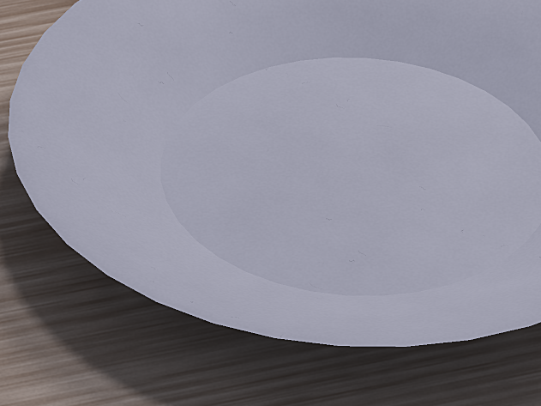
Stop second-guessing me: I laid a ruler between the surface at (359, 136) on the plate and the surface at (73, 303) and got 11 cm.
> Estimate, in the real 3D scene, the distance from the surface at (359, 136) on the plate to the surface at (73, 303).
11 cm
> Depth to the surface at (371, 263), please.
110.9 cm
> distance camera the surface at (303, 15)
119.2 cm
